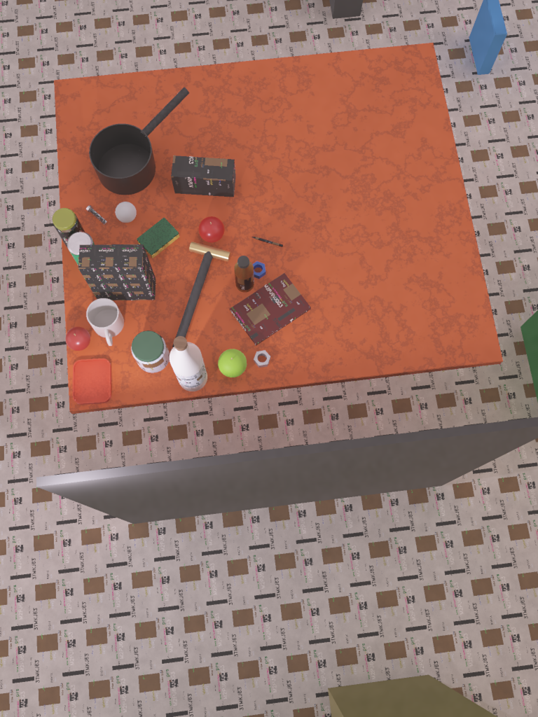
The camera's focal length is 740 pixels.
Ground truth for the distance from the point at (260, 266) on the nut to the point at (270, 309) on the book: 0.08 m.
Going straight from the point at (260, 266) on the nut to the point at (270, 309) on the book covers 0.08 m.
